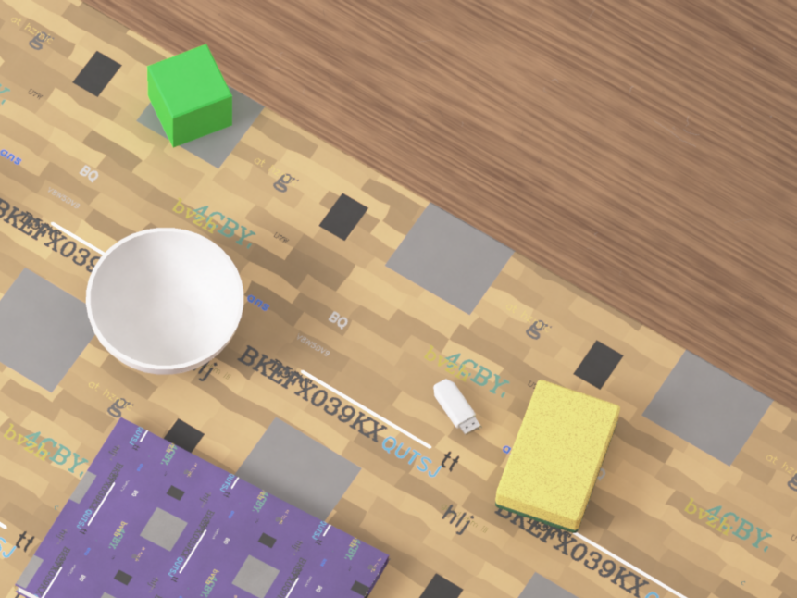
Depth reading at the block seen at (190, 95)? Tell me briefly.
That's 3.36 m.
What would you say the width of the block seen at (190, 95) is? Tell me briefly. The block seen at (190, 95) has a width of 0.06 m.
The stated value is 0.06 m.
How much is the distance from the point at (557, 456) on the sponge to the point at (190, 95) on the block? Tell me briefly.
0.41 m
